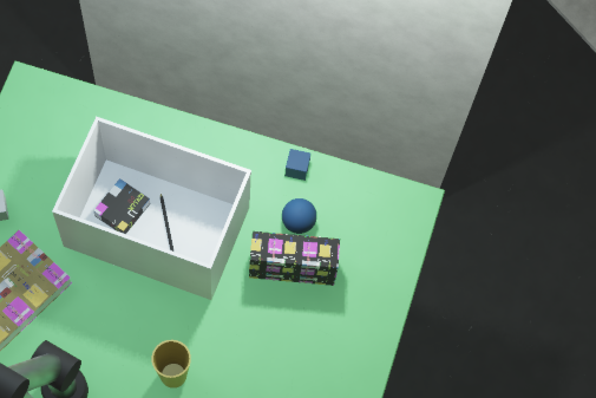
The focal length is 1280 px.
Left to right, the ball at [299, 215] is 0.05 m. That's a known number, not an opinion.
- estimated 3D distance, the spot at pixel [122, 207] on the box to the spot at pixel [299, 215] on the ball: 0.26 m.
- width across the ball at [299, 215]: 0.05 m.
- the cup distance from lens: 1.84 m.
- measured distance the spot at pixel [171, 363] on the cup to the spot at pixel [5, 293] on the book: 0.26 m.
